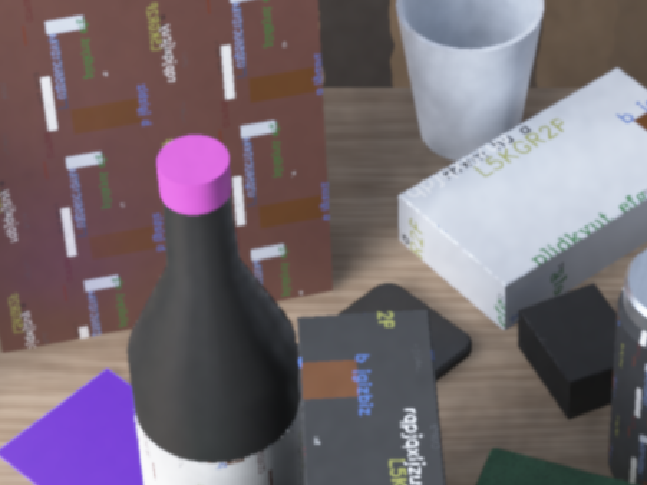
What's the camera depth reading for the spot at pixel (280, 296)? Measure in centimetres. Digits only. 145.1
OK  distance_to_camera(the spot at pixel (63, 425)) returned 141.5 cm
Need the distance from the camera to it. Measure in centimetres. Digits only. 141.5
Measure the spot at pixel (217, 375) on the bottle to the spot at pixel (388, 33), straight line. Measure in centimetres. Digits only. 76.7
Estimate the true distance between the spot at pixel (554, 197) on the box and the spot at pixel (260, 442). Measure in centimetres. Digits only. 33.8
